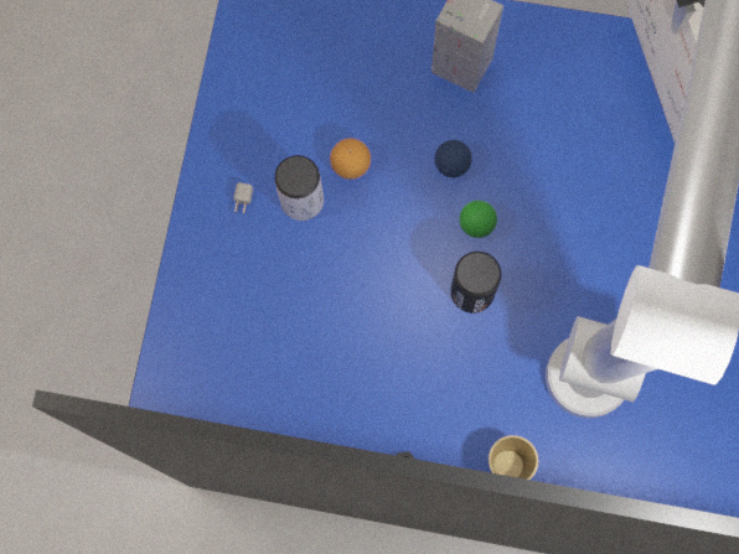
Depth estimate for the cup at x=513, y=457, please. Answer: 6.1 ft
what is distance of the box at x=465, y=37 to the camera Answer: 6 ft
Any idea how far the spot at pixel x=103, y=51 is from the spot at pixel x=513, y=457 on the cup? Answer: 4.9 ft
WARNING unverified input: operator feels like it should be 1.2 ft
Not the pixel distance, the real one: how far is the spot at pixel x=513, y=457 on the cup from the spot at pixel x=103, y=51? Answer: 4.9 ft
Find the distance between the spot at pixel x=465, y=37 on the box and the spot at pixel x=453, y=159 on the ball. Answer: 0.6 ft
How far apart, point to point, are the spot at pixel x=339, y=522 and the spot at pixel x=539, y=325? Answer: 2.9 ft
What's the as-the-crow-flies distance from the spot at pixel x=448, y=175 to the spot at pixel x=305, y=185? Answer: 0.8 ft
